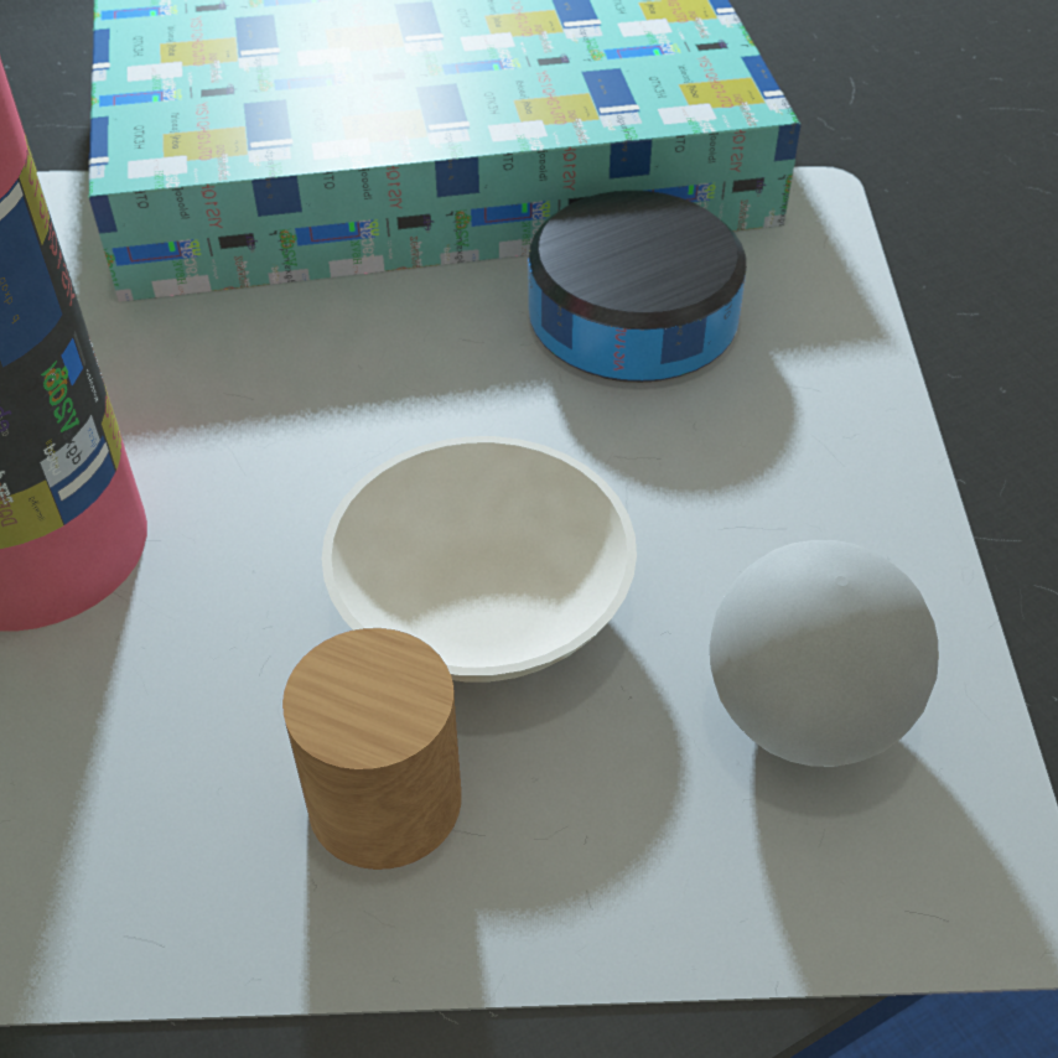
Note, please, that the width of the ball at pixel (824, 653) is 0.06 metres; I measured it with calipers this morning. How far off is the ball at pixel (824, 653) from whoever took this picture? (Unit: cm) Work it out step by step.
Actual span = 6.0 cm, as given
Edge pixels: (743, 572), (904, 733)
Apparent span = √((904 − 743)² + (733 − 572)²) = 228 px
Focal length ≈ 1360 px
Distance = focal length × actual span ÷ apparent span = 1360 × 6.0 ÷ 228 = 35.8 cm
